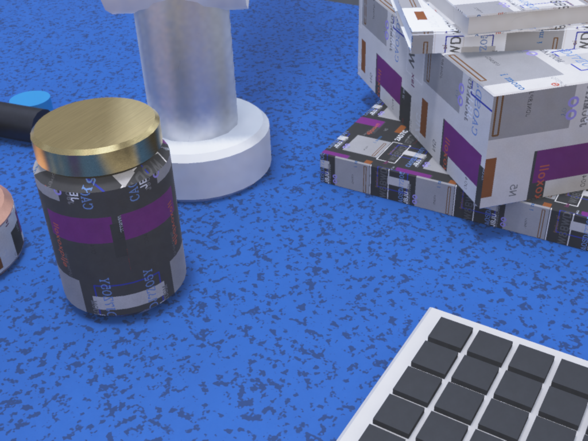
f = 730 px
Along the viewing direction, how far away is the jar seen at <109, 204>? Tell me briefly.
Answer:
342 mm.
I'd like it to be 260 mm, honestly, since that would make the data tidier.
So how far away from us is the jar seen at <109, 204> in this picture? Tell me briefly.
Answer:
Approximately 342 mm.
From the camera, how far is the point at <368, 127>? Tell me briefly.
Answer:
Maybe 511 mm.
